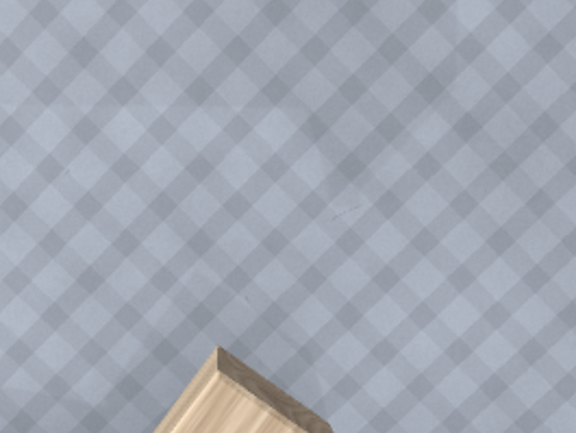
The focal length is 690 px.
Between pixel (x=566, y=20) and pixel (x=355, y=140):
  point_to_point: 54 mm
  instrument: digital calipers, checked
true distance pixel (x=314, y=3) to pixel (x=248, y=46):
18 mm.
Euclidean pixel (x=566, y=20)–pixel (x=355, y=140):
54 mm.
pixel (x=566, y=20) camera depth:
168 mm.
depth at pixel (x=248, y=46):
161 mm.
